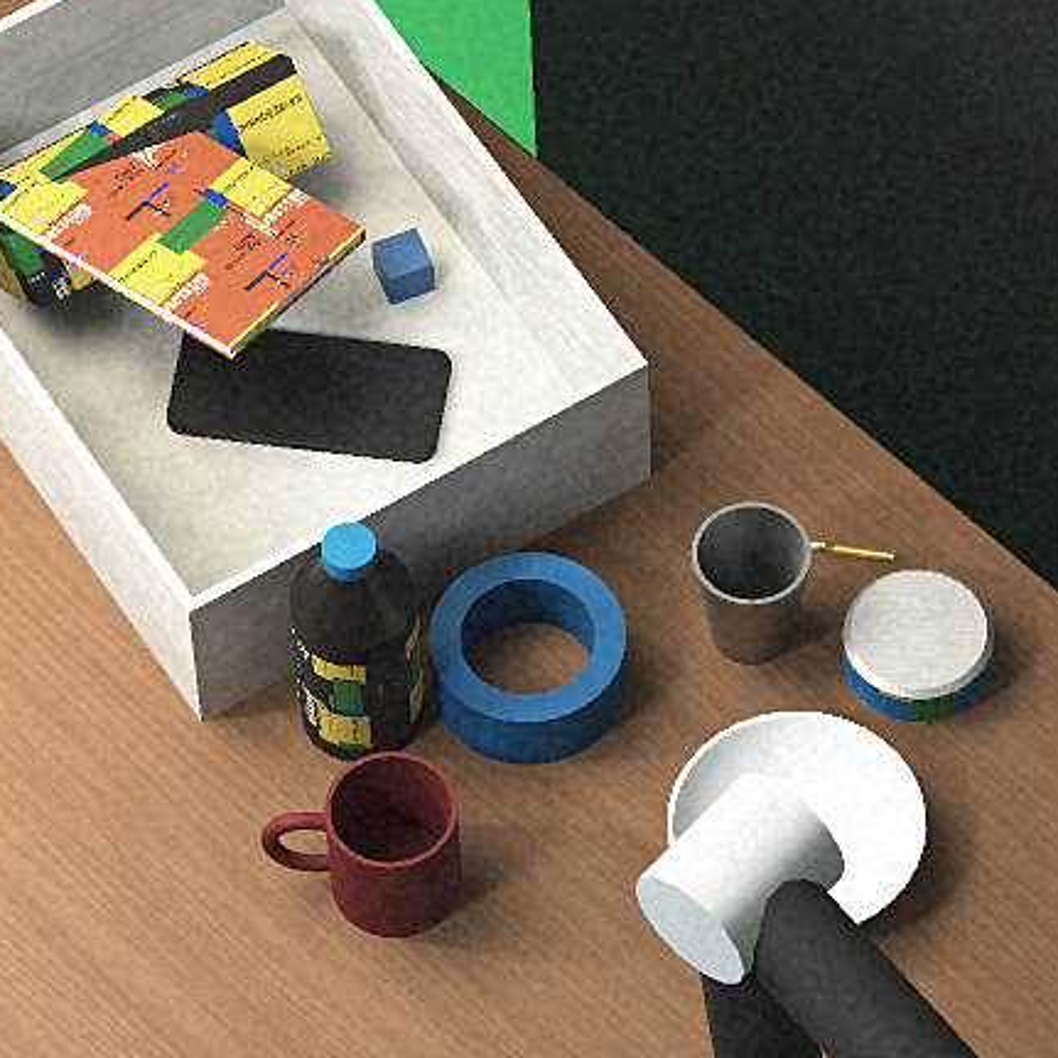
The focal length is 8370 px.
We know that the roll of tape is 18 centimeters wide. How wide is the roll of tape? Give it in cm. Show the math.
Physical size = 18.0 cm, as given
No estimate is needed, so the answer is 18.0 cm.
